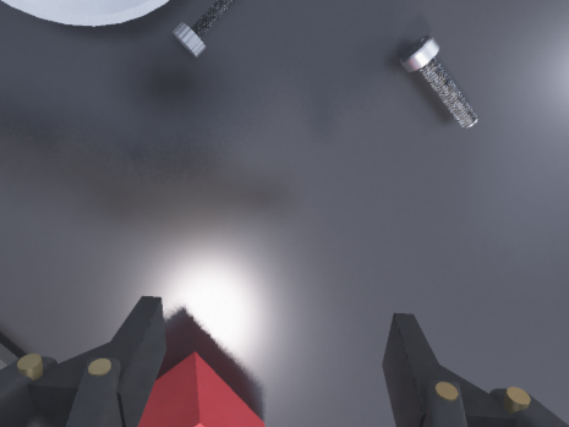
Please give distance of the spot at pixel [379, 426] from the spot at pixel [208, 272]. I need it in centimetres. About 13.4 cm
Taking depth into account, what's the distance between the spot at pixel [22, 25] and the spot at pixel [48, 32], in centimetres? About 0.8 cm
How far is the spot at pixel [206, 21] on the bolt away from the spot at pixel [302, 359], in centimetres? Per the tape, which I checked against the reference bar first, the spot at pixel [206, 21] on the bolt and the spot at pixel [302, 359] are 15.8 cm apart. 15.8 cm
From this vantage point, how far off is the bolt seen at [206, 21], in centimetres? About 16 cm
